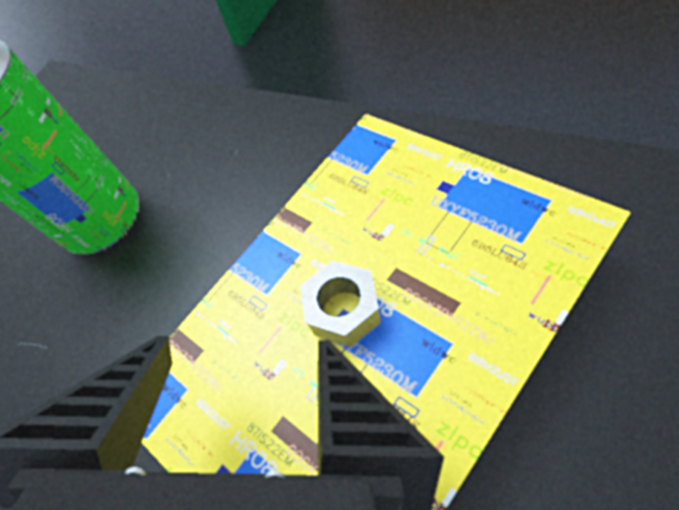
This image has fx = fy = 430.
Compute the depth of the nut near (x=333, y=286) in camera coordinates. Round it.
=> 0.2 meters
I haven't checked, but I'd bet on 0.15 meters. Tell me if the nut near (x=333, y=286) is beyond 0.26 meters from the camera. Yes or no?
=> no
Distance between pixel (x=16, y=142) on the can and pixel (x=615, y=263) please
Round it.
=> 0.32 meters
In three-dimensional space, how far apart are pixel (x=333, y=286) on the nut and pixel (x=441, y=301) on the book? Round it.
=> 0.05 meters
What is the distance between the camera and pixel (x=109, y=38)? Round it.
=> 1.68 meters
